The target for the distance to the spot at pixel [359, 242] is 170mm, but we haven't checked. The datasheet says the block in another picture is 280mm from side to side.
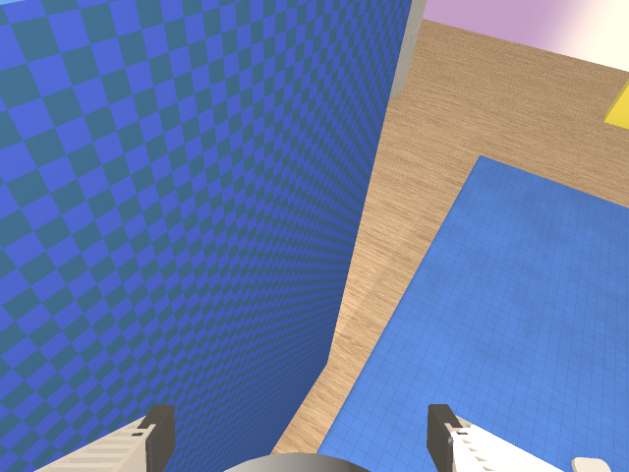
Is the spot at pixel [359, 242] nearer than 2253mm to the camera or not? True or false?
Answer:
true
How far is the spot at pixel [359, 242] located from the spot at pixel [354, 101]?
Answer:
The spot at pixel [359, 242] and the spot at pixel [354, 101] are 1131mm apart.
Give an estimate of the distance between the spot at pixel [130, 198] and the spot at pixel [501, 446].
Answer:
Taking depth into account, the spot at pixel [130, 198] and the spot at pixel [501, 446] are 219mm apart.
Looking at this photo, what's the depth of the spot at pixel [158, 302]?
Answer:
The depth of the spot at pixel [158, 302] is 295mm.
